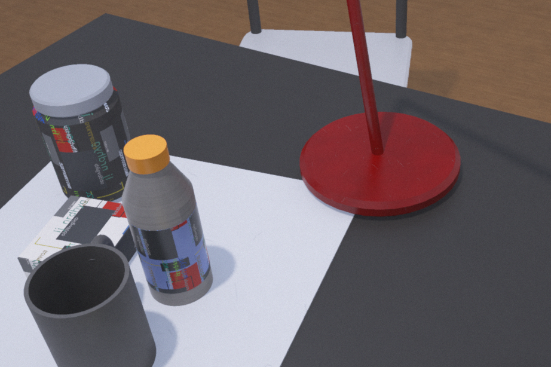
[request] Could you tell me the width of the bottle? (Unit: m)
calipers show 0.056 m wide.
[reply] 0.056 m.
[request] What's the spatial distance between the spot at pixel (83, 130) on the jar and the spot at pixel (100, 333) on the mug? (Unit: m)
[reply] ~0.242 m.
